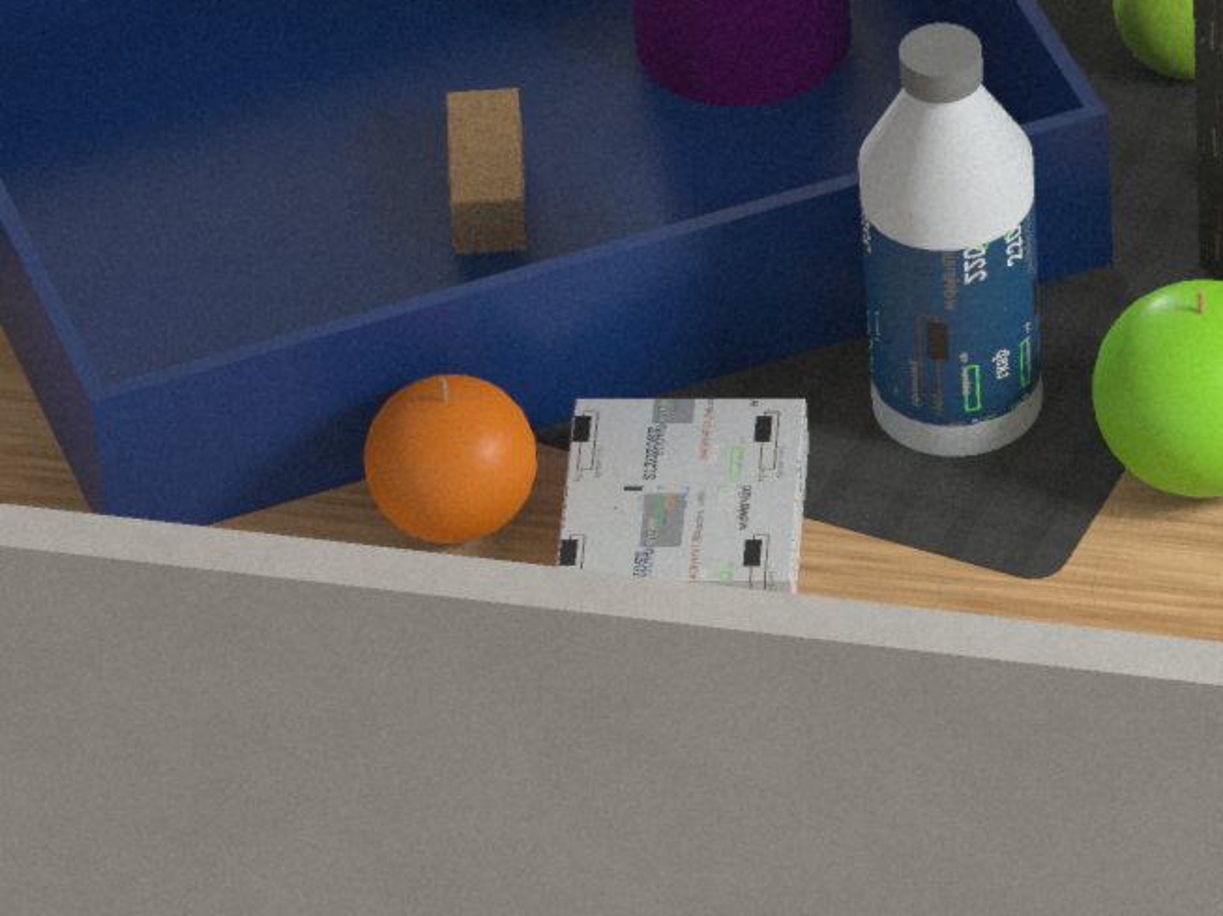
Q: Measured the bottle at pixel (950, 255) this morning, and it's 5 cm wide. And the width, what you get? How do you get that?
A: True size ≈ 5.0 cm (your figure)
So the width is 5.0 cm.
